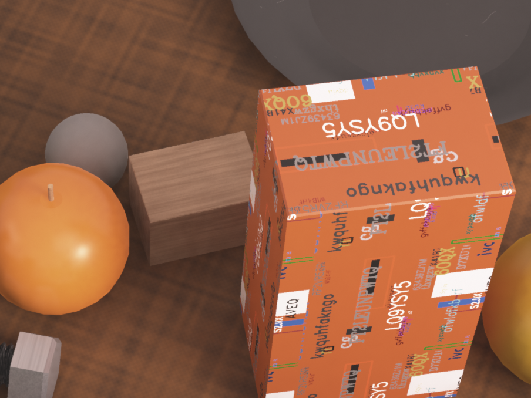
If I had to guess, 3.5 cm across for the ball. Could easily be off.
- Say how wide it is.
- 3.8 cm
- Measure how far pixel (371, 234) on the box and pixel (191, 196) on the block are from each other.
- 15.5 cm
